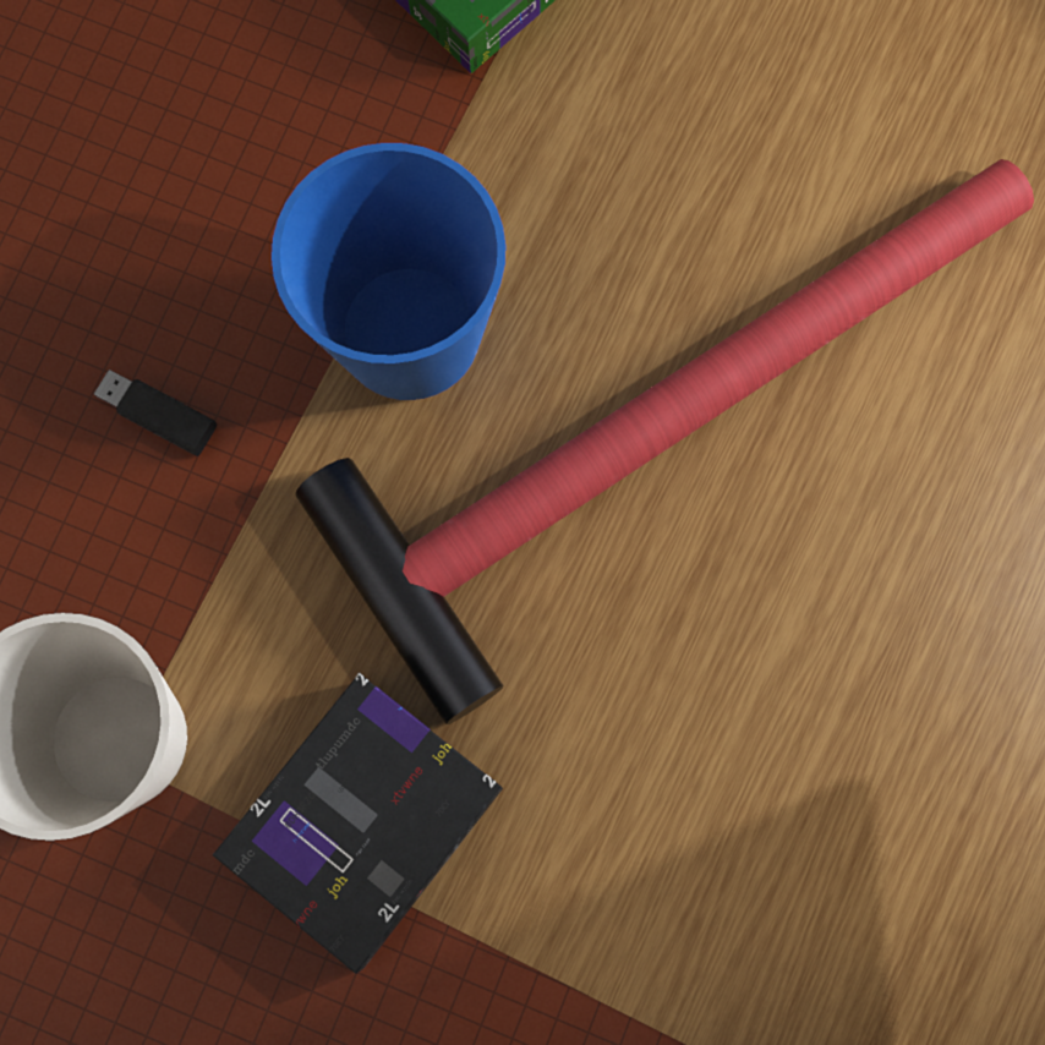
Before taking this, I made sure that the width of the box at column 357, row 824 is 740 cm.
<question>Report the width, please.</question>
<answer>I think there's been a mix-up: it looks like 7 cm, not 740 cm.</answer>
